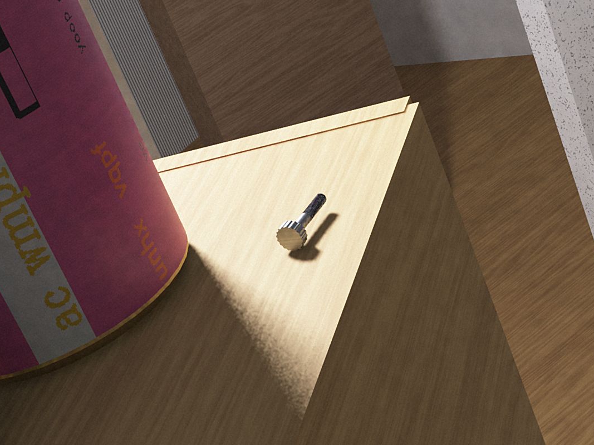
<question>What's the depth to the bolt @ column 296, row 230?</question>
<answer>Approximately 13.8 inches</answer>
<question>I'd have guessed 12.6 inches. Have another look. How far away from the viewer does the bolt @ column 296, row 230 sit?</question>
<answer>Approximately 13.8 inches</answer>
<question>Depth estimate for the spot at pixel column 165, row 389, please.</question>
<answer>Approximately 12.5 inches</answer>
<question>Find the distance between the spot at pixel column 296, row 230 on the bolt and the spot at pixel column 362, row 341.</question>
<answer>Approximately 1.5 inches</answer>
